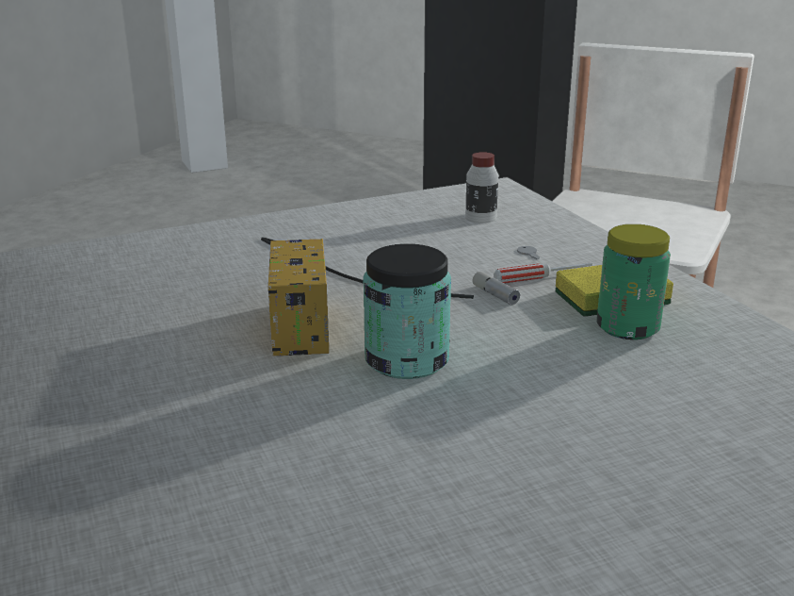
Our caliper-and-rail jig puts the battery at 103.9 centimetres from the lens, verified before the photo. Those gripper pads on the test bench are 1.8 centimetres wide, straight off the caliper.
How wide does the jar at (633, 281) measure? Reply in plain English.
Edge to edge, the jar at (633, 281) spans 6.4 centimetres.

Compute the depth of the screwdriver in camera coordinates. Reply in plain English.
The screwdriver is at a depth of 108.4 centimetres.

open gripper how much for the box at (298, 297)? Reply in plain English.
The true width of the box at (298, 297) is 5.7 centimetres.

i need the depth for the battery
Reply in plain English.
Seen from the camera, the battery lies at a depth of 103.9 centimetres.

